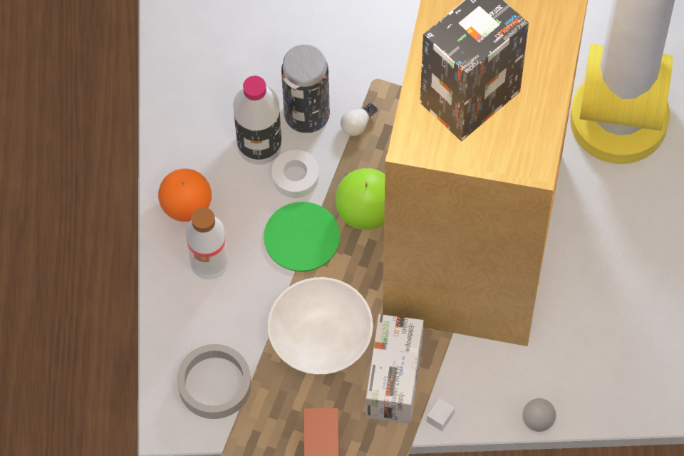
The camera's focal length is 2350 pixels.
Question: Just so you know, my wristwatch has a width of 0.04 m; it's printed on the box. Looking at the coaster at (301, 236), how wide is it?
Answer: 0.1 m

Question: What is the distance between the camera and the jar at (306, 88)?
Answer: 3.08 m

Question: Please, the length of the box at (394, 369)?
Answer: 0.13 m

